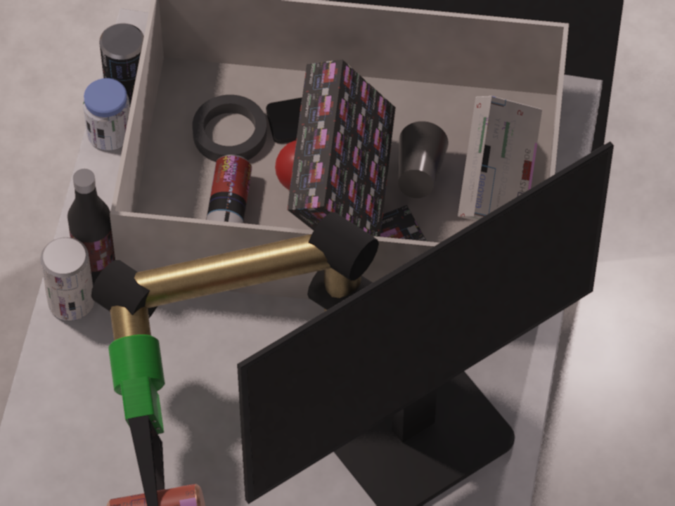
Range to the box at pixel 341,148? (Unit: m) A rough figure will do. 3.9 meters.
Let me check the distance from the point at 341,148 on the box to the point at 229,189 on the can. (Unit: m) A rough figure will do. 0.2 meters.
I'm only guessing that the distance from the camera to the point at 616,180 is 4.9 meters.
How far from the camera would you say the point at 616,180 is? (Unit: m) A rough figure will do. 5.2 meters.
